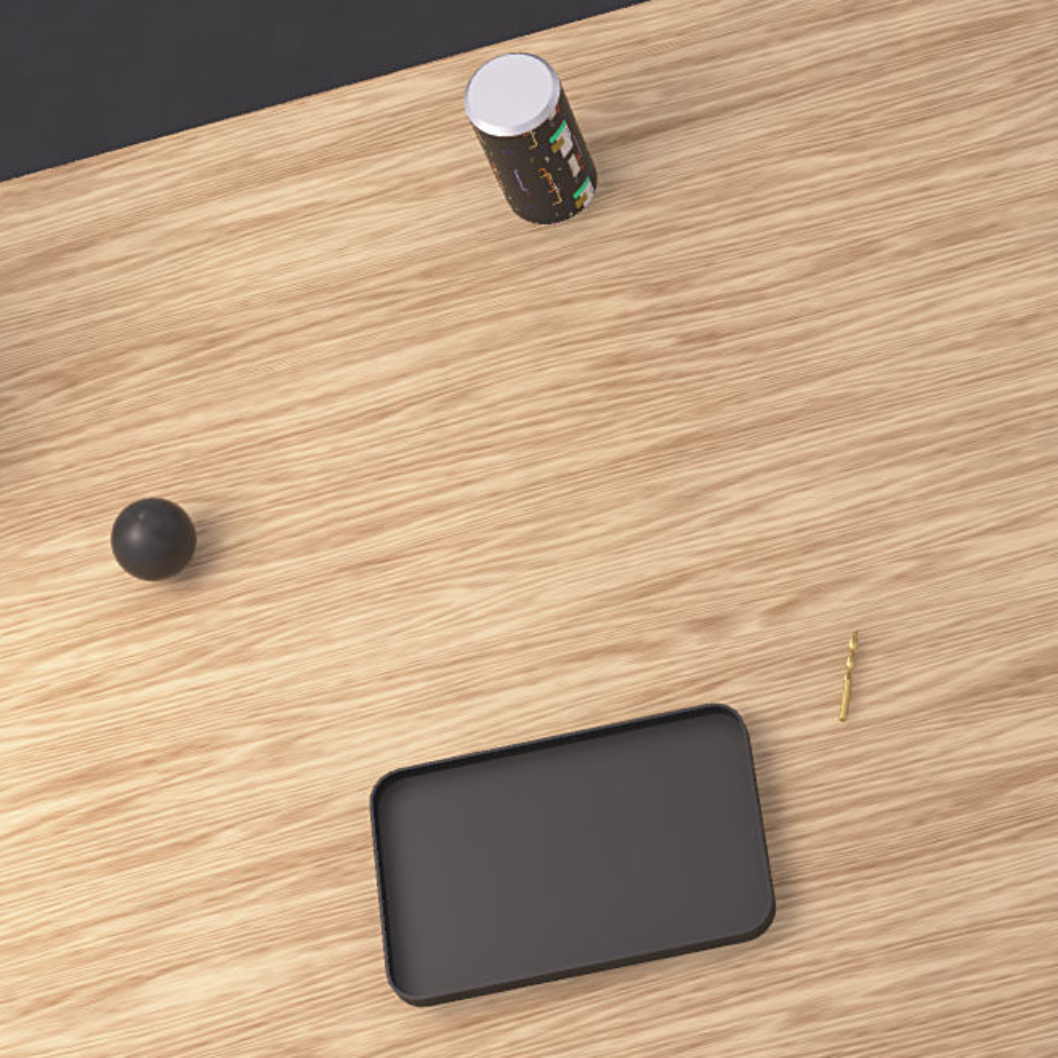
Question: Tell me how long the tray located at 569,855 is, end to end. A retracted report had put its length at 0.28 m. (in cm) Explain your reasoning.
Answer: Depth ≈ 208.9 cm
Edge pixels: (379, 893), (761, 815)
Apparent size = √((761 - 379)² + (893 - 815)²) = 390 px
Focal length ≈ 3300 px
Real size = depth × apparent size / focal length = 208.9 × 390 / 3300 = 24.7 cm
